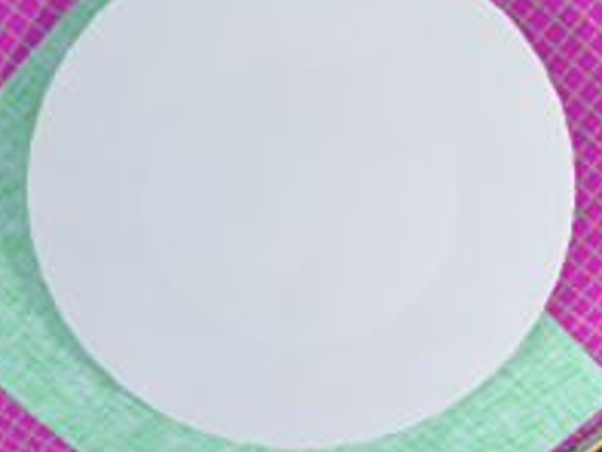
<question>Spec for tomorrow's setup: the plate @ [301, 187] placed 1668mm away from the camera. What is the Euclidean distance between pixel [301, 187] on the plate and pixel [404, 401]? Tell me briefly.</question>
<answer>Close to 128mm.</answer>
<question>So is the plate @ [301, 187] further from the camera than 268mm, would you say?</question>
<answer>yes</answer>
